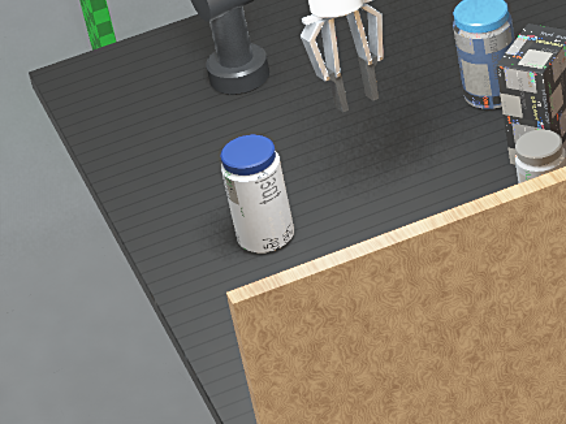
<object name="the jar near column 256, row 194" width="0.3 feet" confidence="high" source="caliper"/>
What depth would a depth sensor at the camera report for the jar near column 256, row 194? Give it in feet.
The depth is 13.5 feet.
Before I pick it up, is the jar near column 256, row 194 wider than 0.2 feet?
Yes
